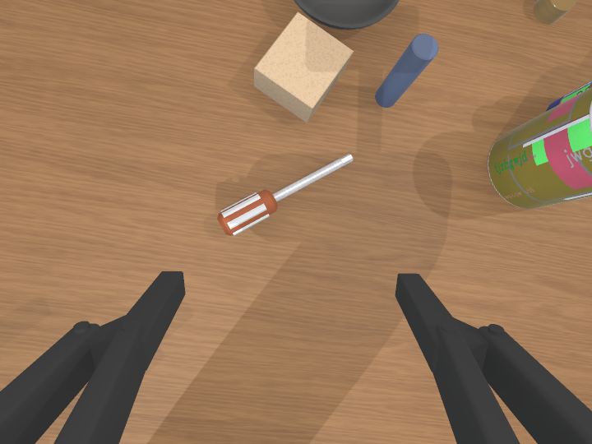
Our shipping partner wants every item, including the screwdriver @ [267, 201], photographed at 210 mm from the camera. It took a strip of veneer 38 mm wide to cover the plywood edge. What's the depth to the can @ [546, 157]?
Close to 267 mm.
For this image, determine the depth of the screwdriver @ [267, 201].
Around 286 mm.
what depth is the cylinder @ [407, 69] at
I'd say 270 mm.
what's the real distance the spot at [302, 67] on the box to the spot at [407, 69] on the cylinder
81 mm
